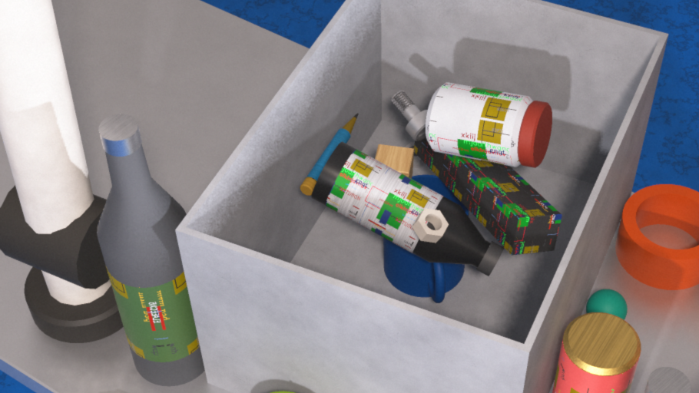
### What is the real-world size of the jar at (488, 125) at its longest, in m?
0.115

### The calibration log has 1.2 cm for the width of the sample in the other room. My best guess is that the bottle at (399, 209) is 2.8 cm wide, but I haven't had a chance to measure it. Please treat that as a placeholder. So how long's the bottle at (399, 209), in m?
0.178

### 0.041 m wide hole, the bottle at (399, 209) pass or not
No.

